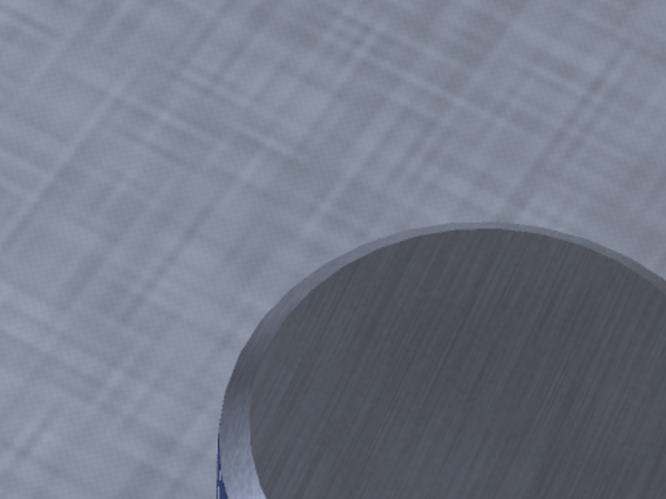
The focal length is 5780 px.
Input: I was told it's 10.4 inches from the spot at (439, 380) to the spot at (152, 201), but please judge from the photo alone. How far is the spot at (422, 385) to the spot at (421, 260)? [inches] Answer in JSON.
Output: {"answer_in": 0.8}
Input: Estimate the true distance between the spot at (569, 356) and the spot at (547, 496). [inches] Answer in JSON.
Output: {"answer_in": 0.9}
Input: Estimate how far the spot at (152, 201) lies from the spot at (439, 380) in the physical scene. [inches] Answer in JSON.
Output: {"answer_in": 6.3}
